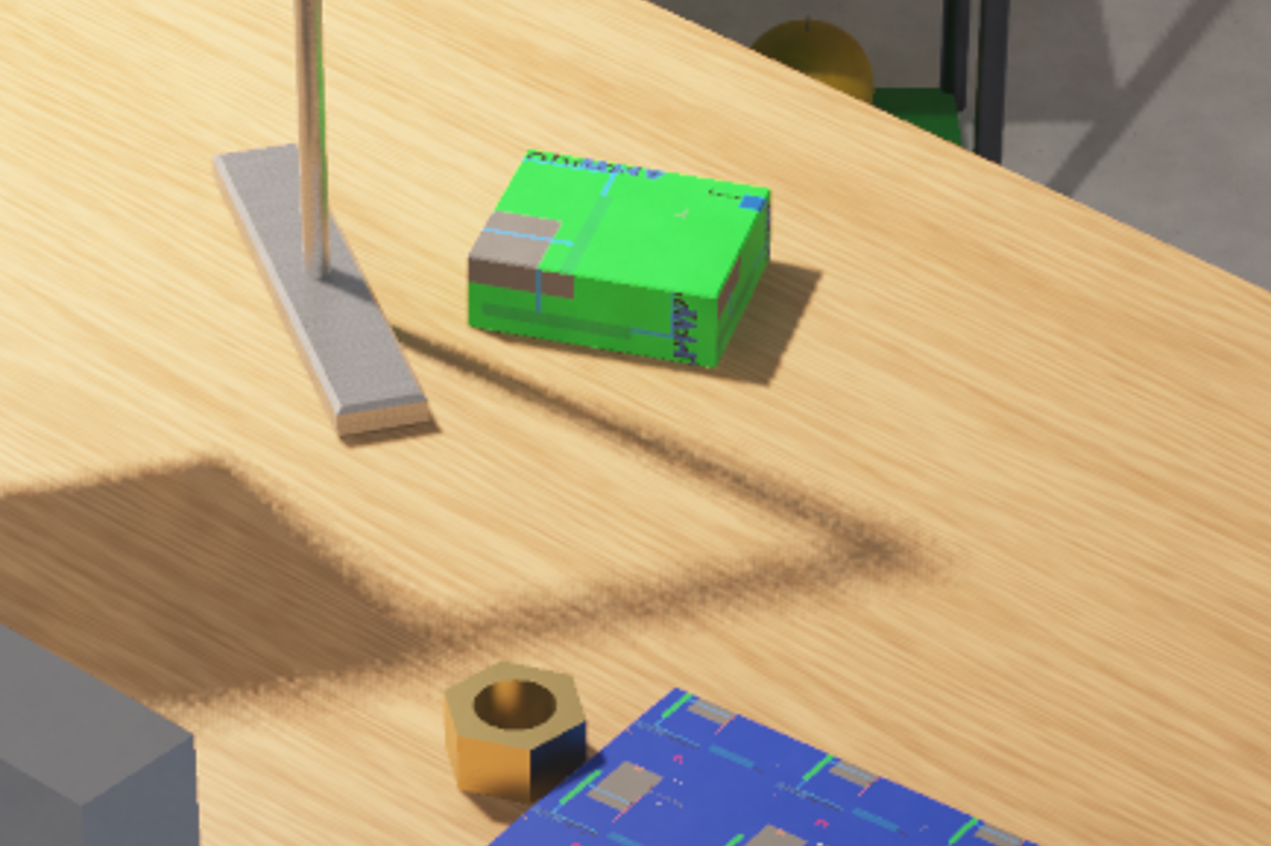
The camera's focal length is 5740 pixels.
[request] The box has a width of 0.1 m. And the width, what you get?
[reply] 0.1 m
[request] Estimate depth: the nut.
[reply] 1.9 m
